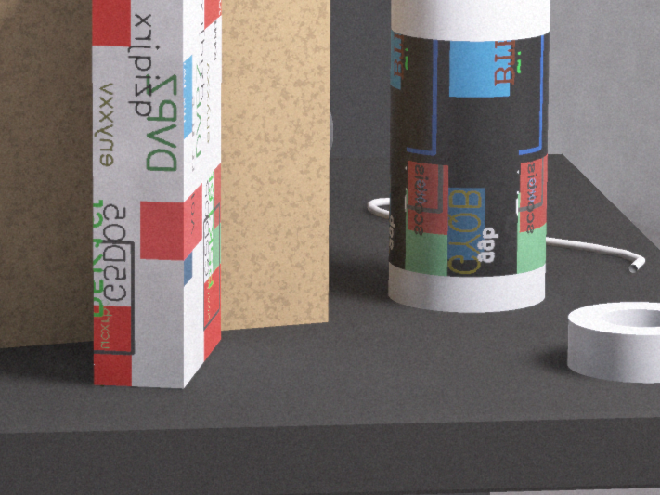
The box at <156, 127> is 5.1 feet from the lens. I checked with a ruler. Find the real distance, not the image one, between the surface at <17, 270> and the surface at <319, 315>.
I get 0.4 feet.
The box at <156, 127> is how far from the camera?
According to the information above, 5.1 feet.
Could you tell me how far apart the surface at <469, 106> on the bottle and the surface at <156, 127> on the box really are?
I get 0.6 feet.
